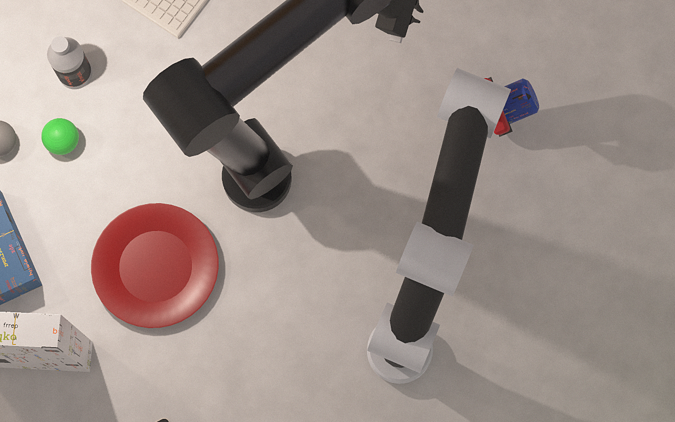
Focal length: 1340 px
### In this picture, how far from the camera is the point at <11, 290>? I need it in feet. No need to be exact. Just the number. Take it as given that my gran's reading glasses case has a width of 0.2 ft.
8

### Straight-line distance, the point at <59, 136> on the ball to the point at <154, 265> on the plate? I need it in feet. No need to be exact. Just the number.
1

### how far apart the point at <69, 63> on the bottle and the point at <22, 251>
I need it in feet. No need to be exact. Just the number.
1

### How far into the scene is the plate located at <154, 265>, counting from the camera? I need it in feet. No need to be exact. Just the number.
8

